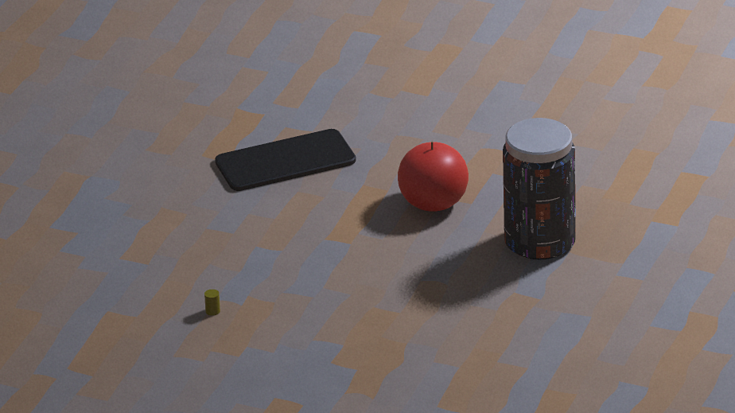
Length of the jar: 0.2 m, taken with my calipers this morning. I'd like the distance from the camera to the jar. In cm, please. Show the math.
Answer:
Physical span = 20.0 cm (given)
Edge pixels: (538, 118), (540, 258)
Span in the image = √((540 - 538)² + (258 - 118)²) = 140 px
Focal length ≈ 4240 px
Distance from the camera = focal length · physical span / span in the image = 4240 · 20.0 / 140 = 605.7 cm
